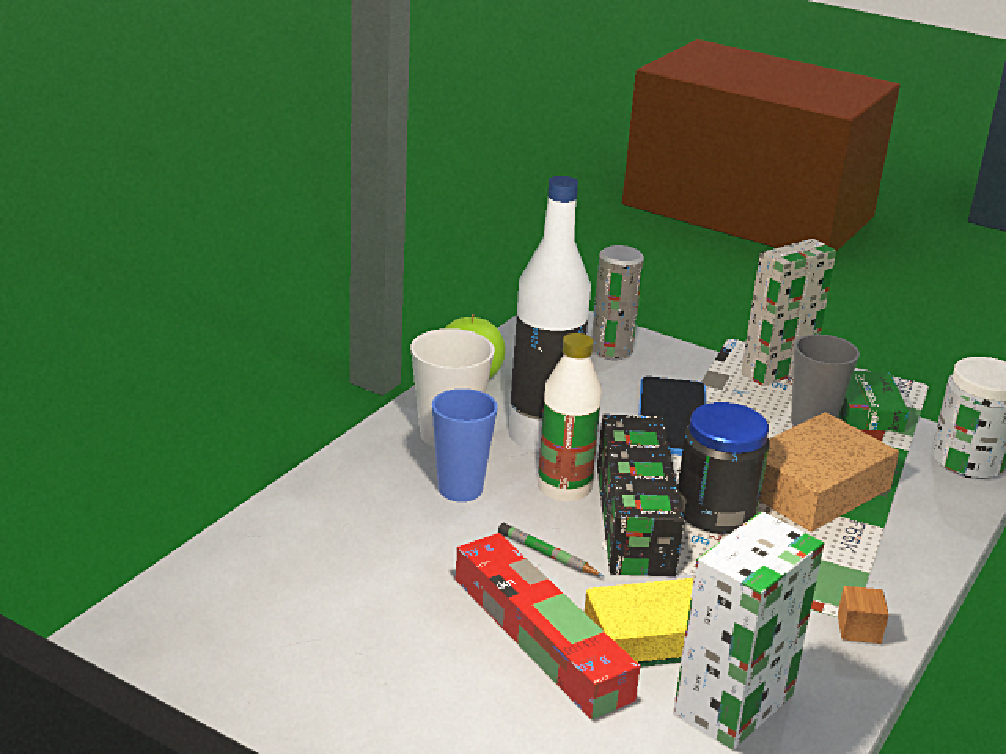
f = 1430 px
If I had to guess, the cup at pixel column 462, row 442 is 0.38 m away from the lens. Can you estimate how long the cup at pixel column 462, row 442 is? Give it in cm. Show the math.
Depth ≈ 146.9 cm
Opposite edges: (465, 388), (465, 500)
Size in the image = 500 - 388 = 112 px
Actual size = depth × size in the image / focal length = 146.9 × 112 / 1430 = 11.5 cm
